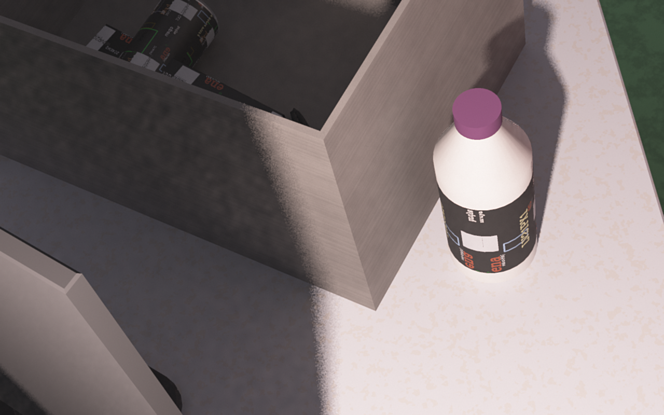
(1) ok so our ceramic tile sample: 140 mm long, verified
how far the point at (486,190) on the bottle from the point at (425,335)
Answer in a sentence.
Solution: Taking depth into account, the point at (486,190) on the bottle and the point at (425,335) are 139 mm apart.
